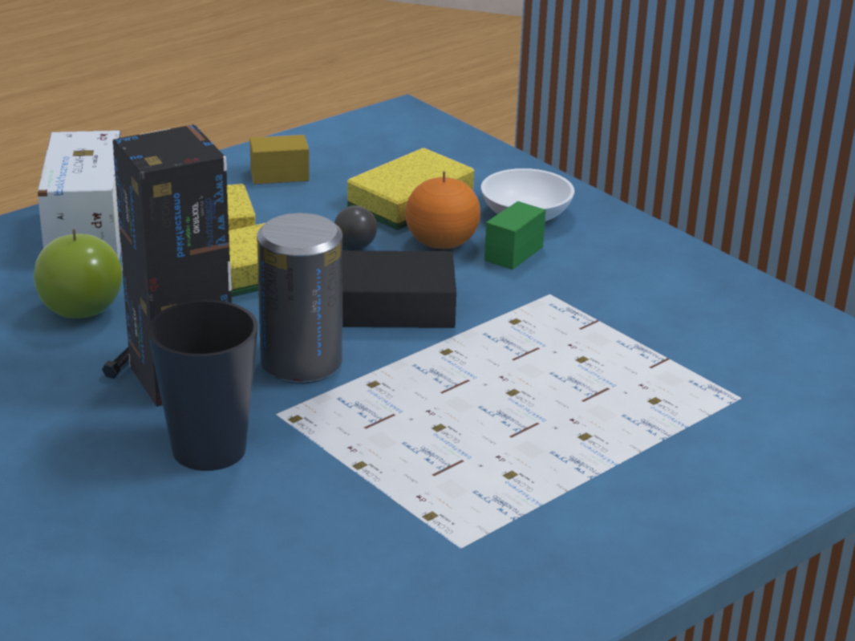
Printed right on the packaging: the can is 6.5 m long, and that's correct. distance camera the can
roughly 1.24 m
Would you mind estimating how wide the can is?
roughly 0.06 m
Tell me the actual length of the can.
It looks closer to 0.13 m, so I'd double-check that 6.5 m.
